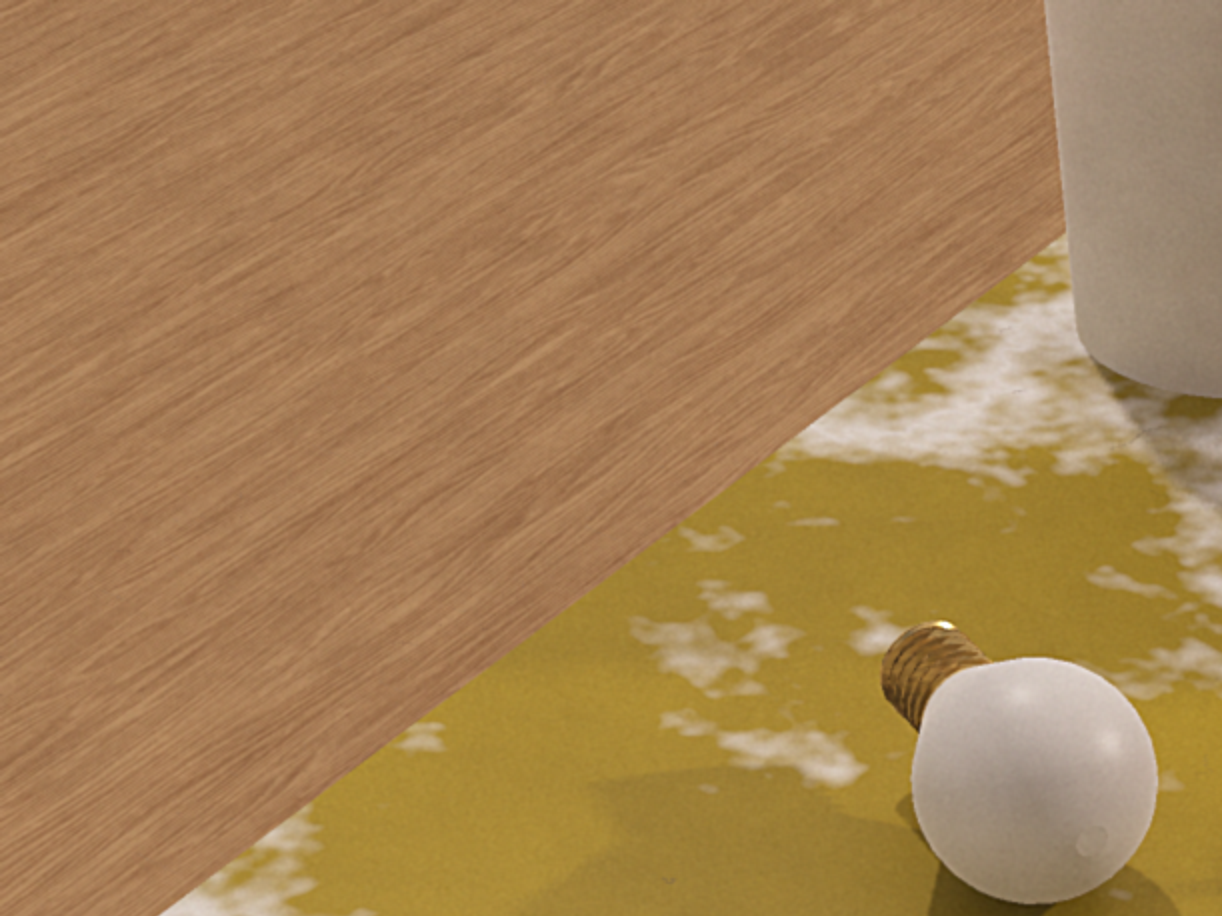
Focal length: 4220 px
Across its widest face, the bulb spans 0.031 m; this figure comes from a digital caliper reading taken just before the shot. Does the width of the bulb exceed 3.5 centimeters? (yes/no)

no

